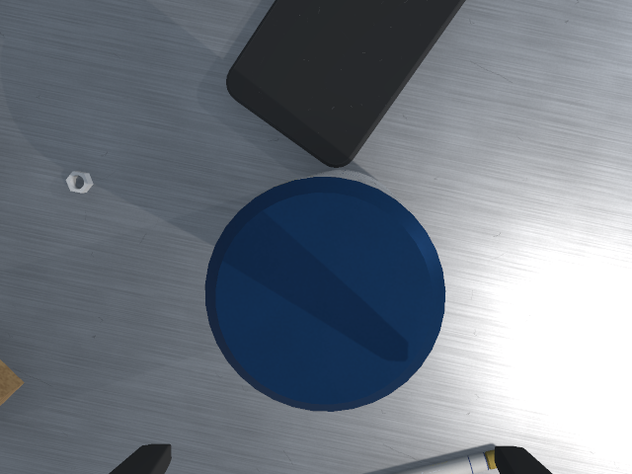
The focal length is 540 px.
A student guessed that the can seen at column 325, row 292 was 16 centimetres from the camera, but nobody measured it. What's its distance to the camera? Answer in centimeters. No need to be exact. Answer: 14
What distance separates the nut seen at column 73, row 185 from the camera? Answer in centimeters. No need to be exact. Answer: 27
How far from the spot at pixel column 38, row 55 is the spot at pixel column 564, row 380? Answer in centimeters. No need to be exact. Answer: 30
